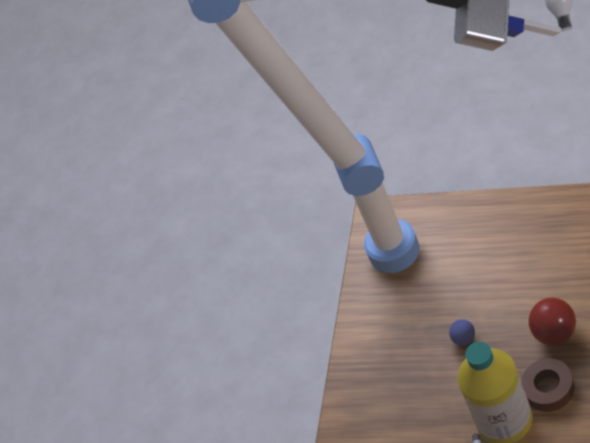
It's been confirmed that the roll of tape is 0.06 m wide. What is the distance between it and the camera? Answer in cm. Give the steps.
True size ≈ 6.0 cm (as stated)
Endpoints: (526, 392), (572, 377)
Size in pixels = √((572 - 526)² + (392 - 377)²) = 48 px
Focal length ≈ 1540 px
Depth = focal length × true size / size in pixels = 1540 × 6.0 / 48 = 192.5 cm
